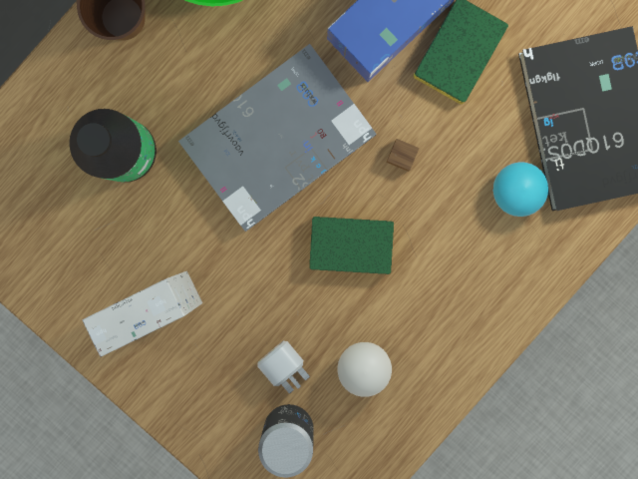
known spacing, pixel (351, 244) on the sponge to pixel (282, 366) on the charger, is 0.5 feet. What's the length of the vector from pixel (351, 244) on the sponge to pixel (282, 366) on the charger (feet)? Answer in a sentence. The distance from pixel (351, 244) on the sponge to pixel (282, 366) on the charger is 0.5 feet.
